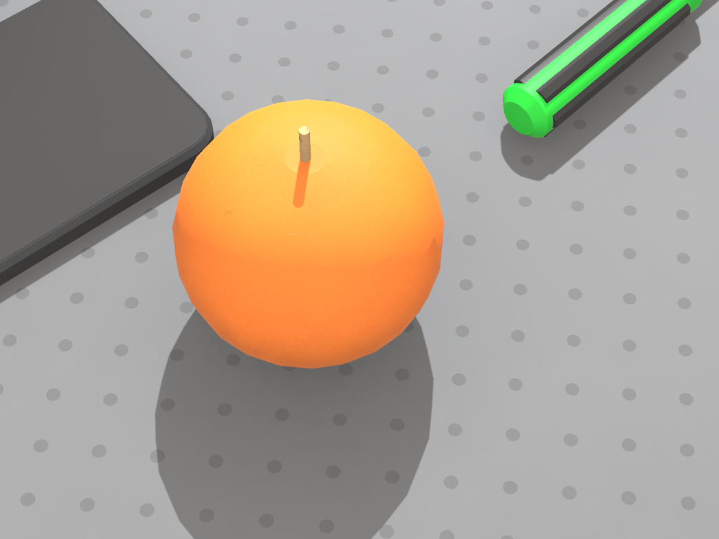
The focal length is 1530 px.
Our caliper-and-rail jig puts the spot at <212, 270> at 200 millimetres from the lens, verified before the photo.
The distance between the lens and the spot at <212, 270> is 200 millimetres.
